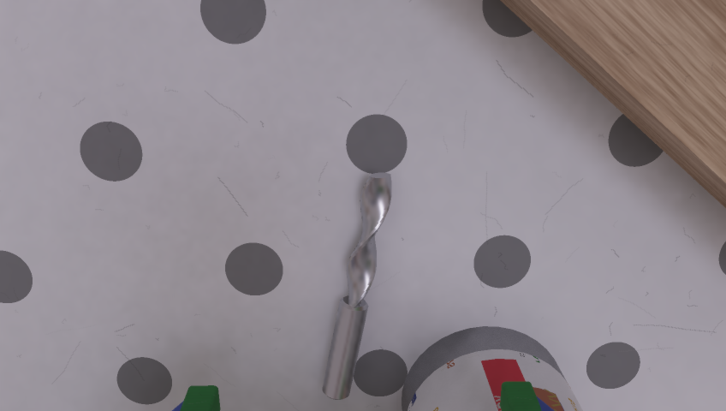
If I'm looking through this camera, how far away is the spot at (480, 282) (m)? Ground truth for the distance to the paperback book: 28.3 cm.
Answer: 0.223 m.
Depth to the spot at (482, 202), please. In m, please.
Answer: 0.214 m.
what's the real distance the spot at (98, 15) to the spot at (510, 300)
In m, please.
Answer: 0.155 m.
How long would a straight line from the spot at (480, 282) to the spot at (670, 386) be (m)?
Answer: 0.081 m.
